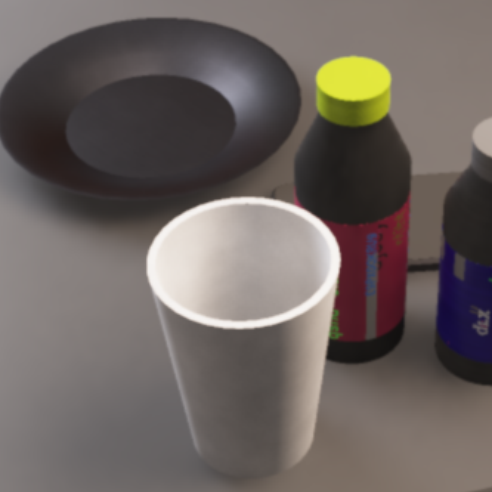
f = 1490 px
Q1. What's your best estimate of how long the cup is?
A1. 11.6 cm.

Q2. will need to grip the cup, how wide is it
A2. 6.6 cm.

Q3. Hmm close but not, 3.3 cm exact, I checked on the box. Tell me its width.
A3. 3.3 cm.

